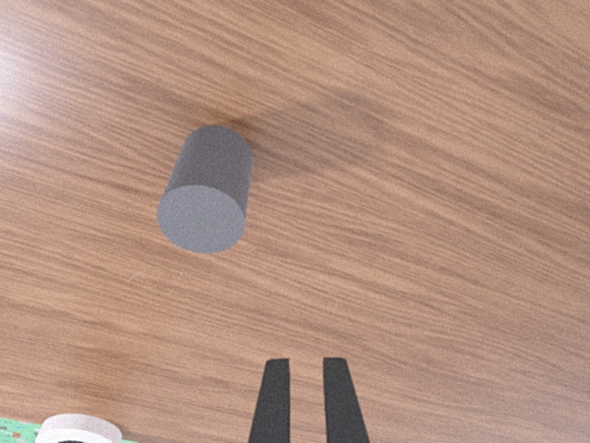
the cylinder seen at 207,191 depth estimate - 20.9 centimeters
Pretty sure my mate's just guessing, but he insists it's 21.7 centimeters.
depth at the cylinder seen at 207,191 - 20.9 centimeters
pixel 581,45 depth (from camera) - 23.1 centimeters
